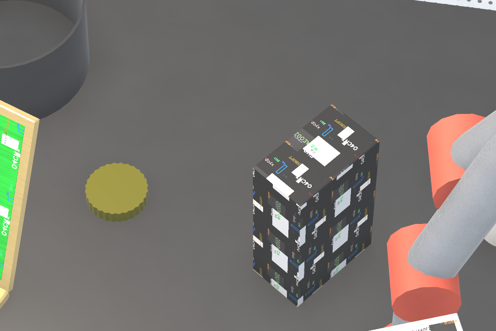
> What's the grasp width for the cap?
0.06m
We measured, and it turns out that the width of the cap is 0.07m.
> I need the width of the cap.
0.07m
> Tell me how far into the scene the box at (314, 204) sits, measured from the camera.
2.02m
